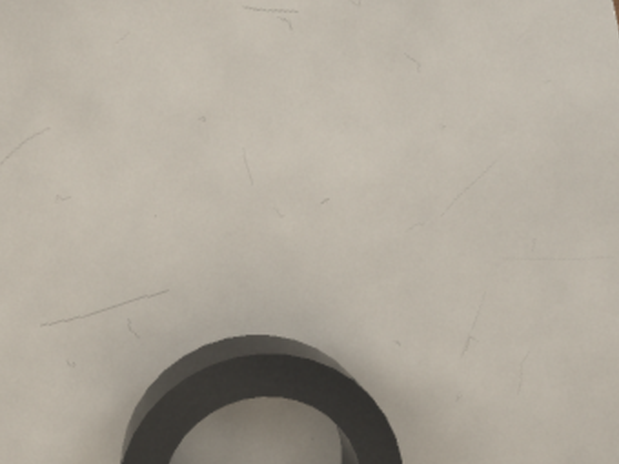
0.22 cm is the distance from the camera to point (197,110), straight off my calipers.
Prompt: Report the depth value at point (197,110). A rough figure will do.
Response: It looks closer to 0.22 m, so I'd double-check that 0.22 cm.

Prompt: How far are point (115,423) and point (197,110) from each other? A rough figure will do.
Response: Somewhere around 0.13 m.

